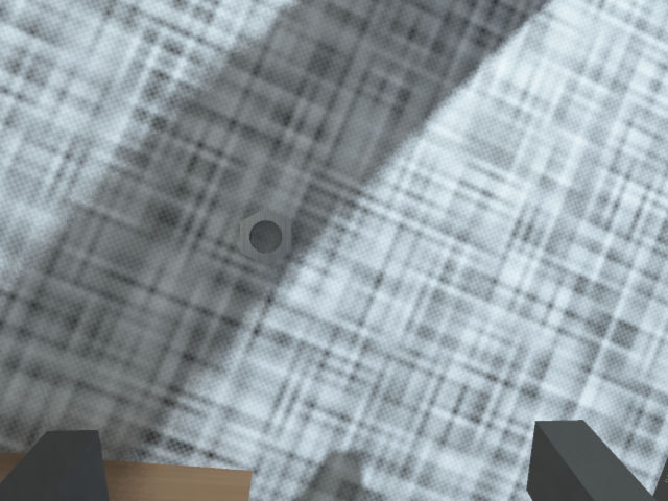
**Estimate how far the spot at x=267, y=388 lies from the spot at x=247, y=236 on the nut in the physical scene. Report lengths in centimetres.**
6.2

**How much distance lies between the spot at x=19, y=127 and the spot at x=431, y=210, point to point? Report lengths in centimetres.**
16.3

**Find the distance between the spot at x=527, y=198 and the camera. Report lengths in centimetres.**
19.6

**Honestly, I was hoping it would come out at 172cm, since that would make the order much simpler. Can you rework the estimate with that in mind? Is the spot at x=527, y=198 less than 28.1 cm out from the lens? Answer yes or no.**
Yes

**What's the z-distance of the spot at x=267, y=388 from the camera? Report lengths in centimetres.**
18.5

